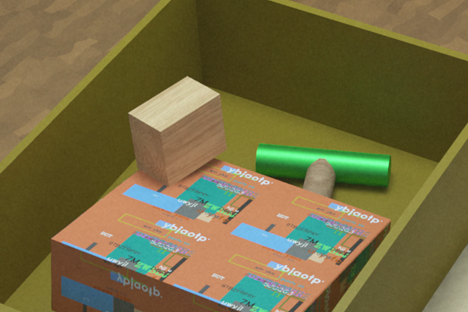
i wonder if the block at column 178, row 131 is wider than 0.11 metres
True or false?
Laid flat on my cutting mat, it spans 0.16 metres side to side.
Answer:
true
